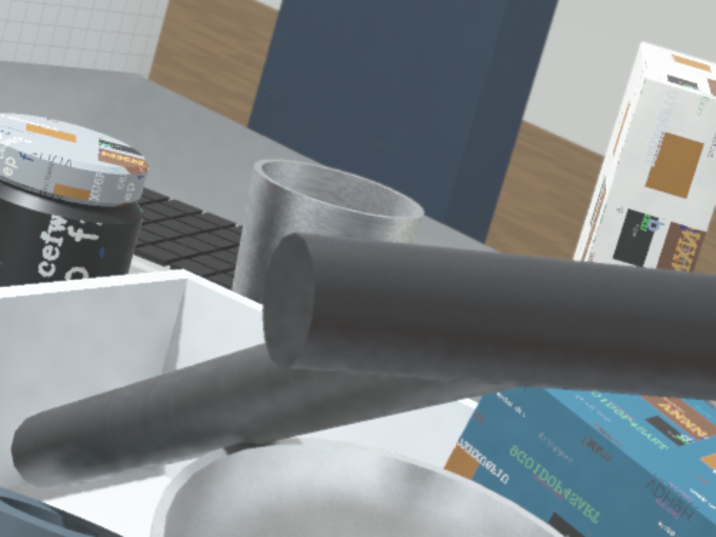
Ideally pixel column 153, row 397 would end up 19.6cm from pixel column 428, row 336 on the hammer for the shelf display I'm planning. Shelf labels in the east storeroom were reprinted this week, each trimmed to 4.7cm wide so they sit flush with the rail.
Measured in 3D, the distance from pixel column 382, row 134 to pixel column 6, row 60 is 165.8cm.
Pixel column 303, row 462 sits 69.2cm from the camera.
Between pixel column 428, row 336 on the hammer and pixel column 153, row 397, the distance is 21cm.
